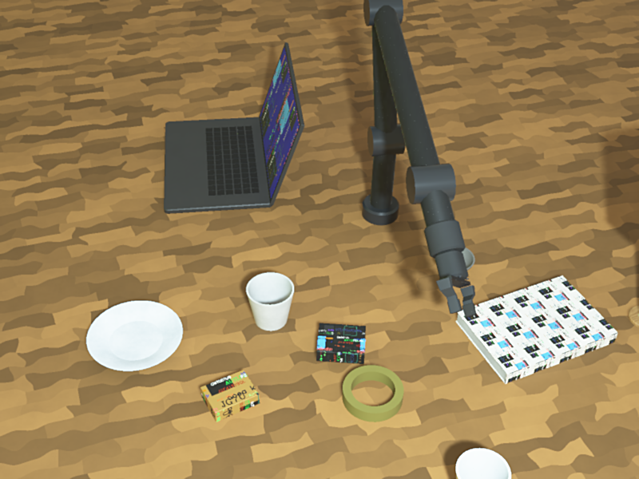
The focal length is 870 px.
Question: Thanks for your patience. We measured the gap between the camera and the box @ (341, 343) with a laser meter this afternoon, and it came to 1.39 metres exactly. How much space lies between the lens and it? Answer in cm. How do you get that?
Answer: Depth ≈ 139.0 cm (from the question)
There's nothing to calculate: the depth is 139.0 cm.
